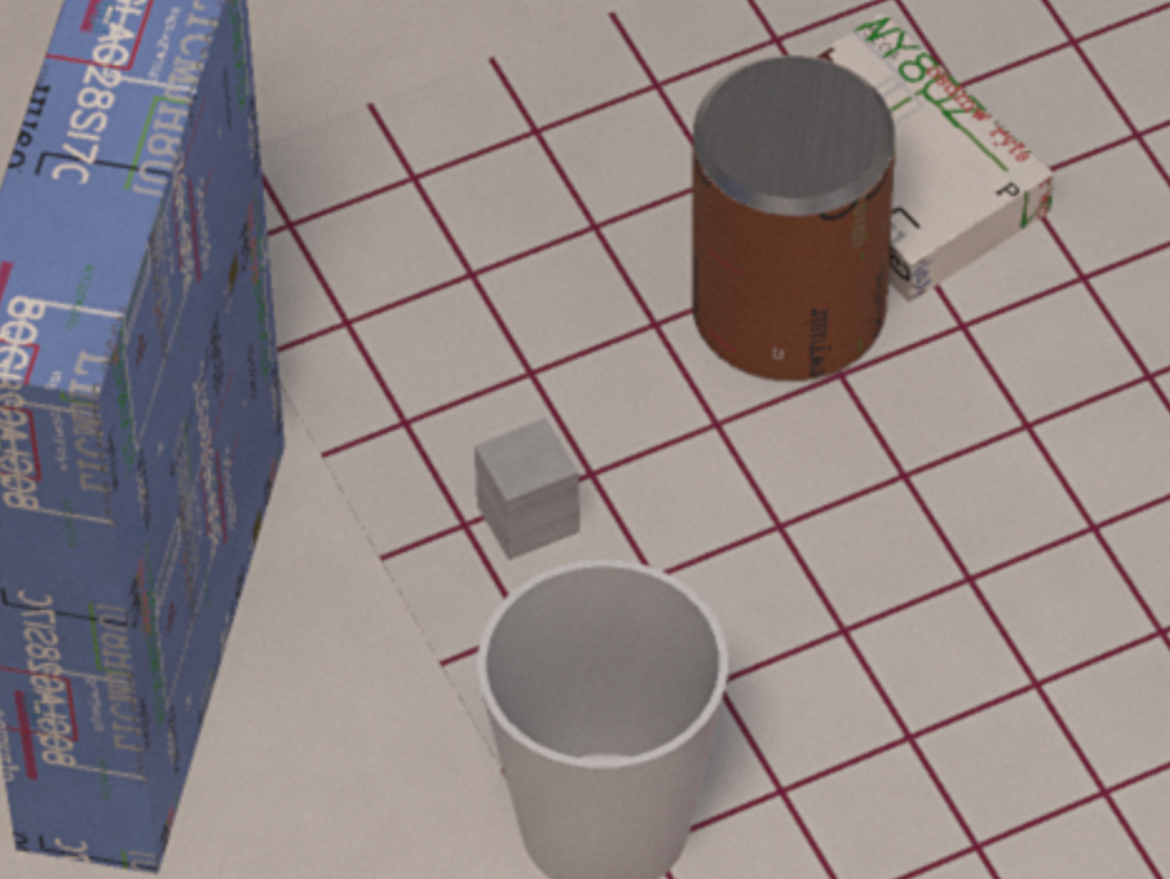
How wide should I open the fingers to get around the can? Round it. 7 cm
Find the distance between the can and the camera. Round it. 225 cm
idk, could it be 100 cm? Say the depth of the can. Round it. 225 cm
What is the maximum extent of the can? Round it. 12 cm
